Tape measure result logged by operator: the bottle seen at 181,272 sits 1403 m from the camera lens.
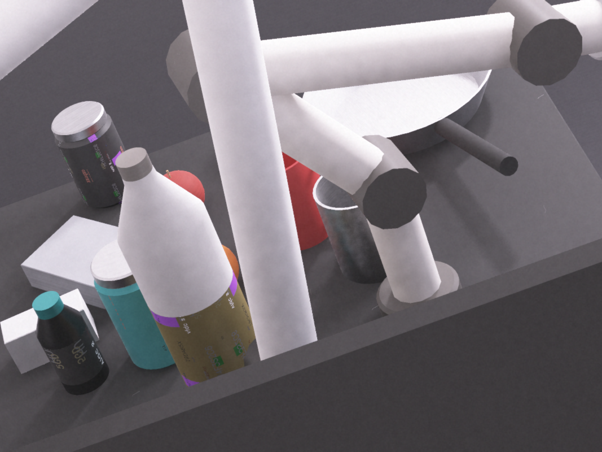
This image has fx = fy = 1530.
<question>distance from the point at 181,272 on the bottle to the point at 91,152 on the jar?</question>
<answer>493mm</answer>
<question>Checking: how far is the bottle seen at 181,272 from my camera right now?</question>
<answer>1403 m can't be right. It looks like about 1403mm.</answer>
